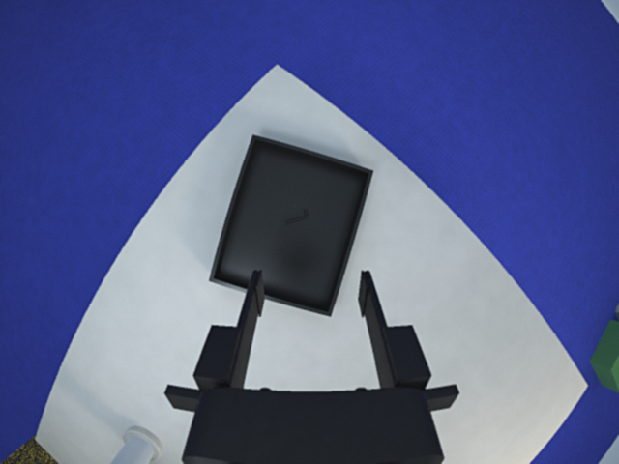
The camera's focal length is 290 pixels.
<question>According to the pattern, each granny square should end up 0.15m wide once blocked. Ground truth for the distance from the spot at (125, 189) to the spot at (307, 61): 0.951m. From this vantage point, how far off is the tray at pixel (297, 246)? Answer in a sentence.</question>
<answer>Measured from the camera, the tray at pixel (297, 246) is 0.437m away.</answer>
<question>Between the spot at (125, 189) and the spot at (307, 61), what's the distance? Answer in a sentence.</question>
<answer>As the crow flies, the spot at (125, 189) to the spot at (307, 61) is 0.951m.</answer>
